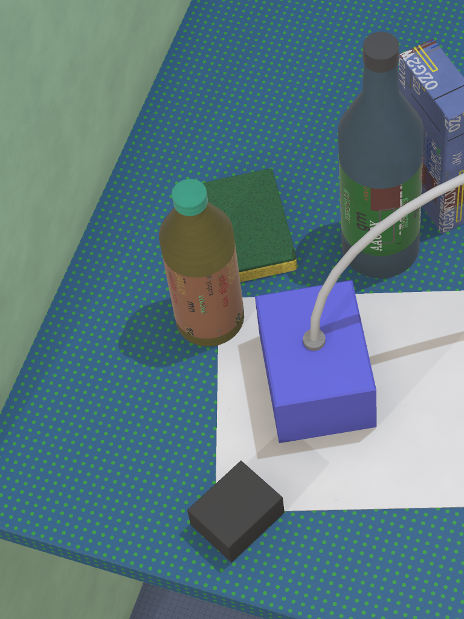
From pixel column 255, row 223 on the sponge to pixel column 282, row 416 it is 0.8 ft.
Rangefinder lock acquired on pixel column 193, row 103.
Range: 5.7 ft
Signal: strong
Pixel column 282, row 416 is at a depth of 4.8 ft.
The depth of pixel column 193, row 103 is 5.7 ft.
